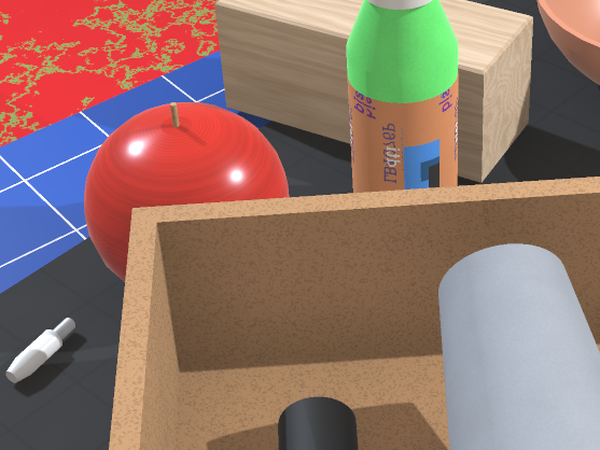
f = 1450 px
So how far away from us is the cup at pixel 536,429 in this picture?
Approximately 0.435 m

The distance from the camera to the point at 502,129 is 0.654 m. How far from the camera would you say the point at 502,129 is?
0.654 m

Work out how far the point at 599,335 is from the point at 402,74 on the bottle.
Approximately 0.129 m

